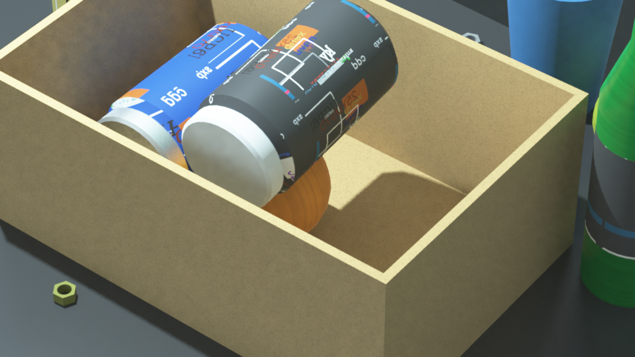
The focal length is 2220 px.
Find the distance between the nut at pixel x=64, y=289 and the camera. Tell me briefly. The depth is 1.34 metres.
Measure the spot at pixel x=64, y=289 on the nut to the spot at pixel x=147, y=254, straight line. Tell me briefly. I'd say 0.07 metres.
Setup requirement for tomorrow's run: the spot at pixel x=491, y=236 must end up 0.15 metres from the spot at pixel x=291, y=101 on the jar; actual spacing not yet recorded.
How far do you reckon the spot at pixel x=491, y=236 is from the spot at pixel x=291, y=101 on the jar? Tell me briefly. About 0.14 metres.
